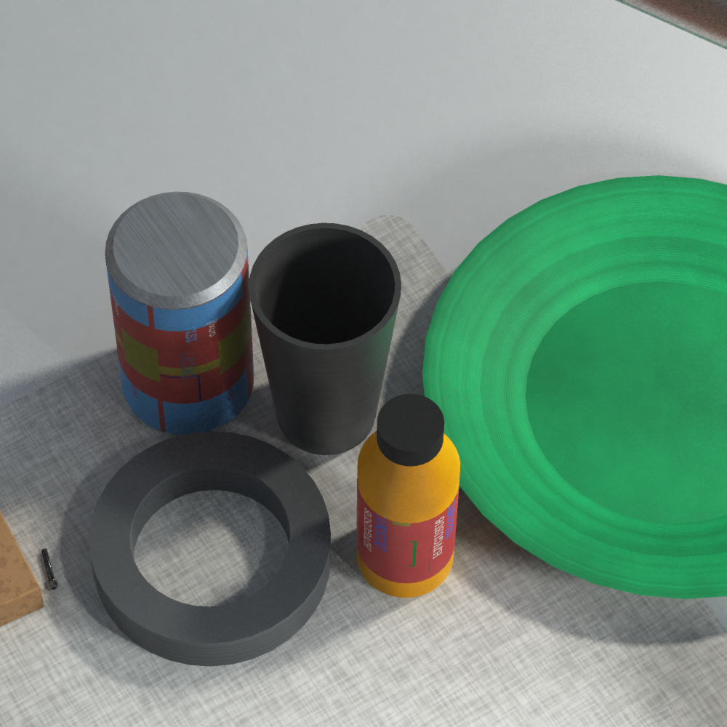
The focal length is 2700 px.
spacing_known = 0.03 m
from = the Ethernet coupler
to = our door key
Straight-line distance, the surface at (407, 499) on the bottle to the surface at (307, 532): 0.08 m.
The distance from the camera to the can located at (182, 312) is 1.24 m.
